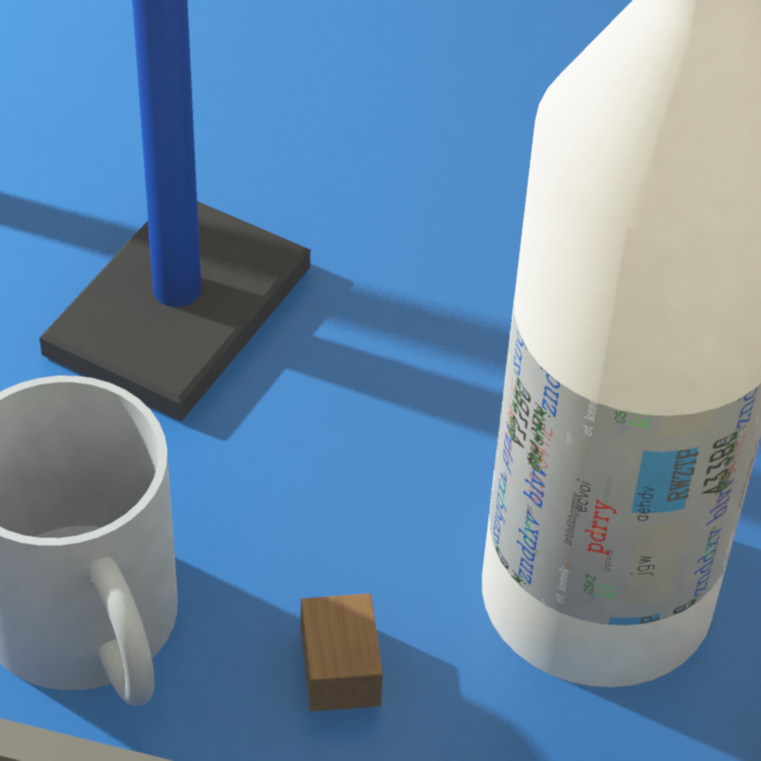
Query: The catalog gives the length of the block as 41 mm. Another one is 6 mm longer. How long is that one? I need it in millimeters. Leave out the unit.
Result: 47
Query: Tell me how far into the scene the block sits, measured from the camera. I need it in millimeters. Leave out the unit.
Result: 757
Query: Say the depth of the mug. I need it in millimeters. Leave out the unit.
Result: 800
